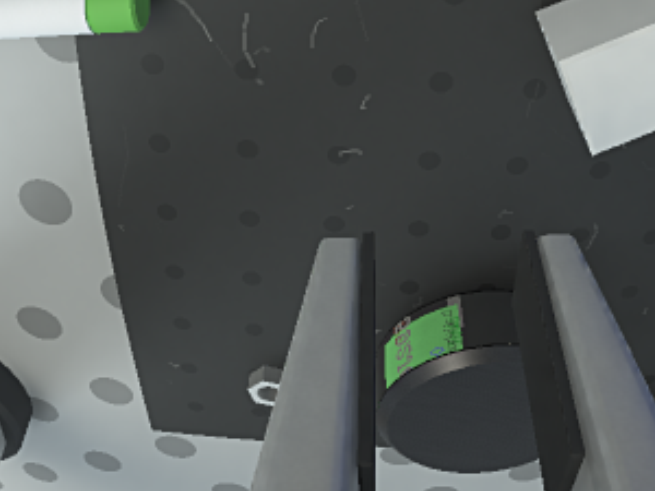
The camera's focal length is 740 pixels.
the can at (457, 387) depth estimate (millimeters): 255
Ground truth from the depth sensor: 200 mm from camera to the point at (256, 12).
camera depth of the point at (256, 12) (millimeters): 200
